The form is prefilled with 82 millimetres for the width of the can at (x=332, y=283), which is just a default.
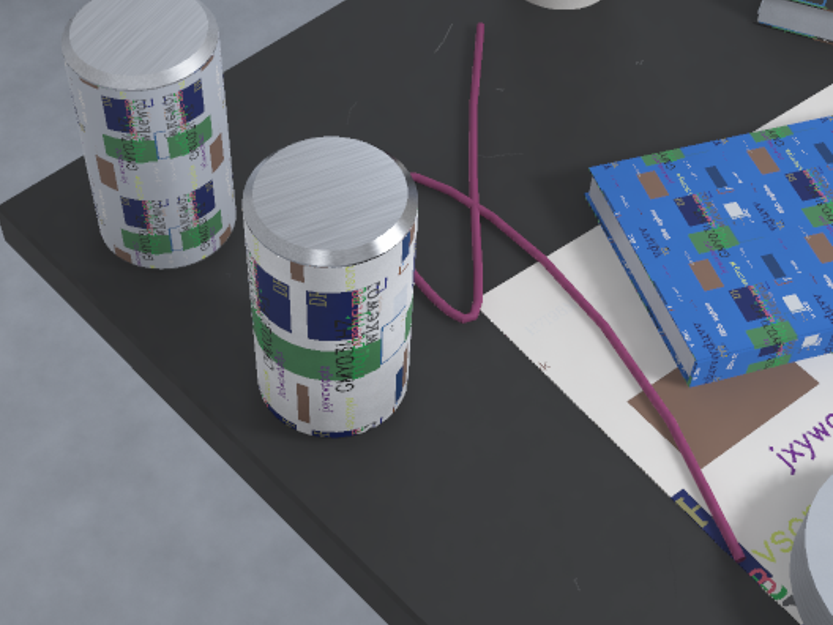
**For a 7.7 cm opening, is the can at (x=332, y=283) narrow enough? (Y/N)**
Y

